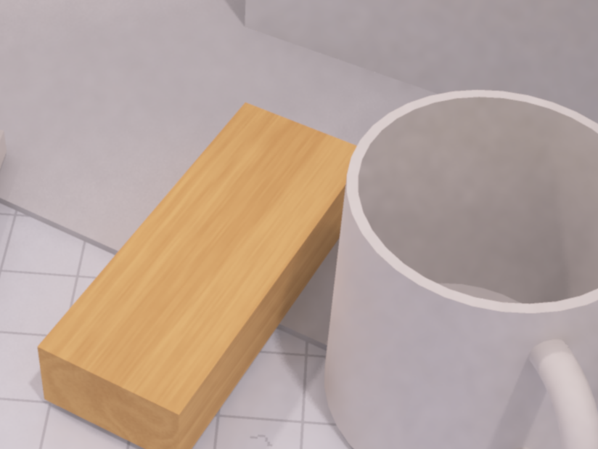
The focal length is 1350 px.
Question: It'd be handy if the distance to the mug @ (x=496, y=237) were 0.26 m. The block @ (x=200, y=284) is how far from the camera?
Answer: The camera is separated from the block @ (x=200, y=284) by 0.411 m.

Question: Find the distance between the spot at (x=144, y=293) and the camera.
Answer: The distance between the lens and the spot at (x=144, y=293) is 0.407 m.

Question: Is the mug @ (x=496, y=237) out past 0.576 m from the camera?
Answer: No

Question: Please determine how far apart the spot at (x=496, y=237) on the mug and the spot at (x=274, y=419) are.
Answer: The Euclidean distance from the spot at (x=496, y=237) on the mug to the spot at (x=274, y=419) measures 0.09 m.

